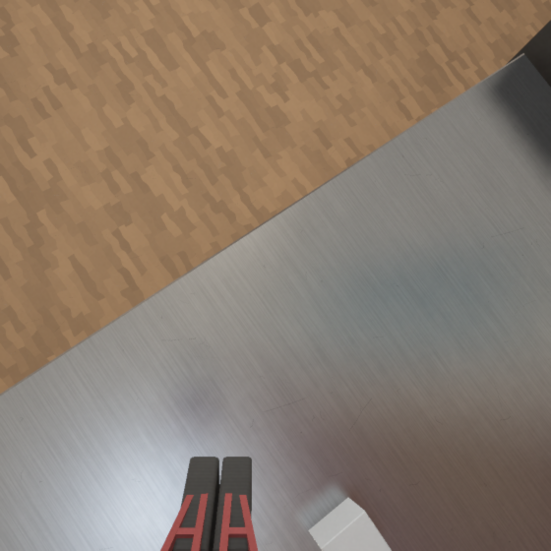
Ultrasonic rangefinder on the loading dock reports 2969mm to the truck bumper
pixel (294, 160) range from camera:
1328mm
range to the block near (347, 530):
382mm
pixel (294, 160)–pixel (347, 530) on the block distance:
1077mm
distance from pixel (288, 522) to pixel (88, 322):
878mm
